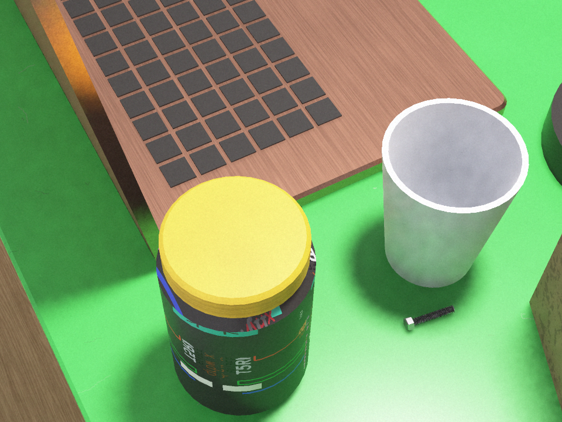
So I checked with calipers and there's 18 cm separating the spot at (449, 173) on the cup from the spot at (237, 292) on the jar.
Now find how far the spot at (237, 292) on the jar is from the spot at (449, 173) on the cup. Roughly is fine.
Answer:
18 cm
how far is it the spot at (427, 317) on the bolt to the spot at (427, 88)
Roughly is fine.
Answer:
16 cm
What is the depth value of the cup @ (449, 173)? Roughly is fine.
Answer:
51 cm
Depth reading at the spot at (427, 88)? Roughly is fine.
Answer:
58 cm
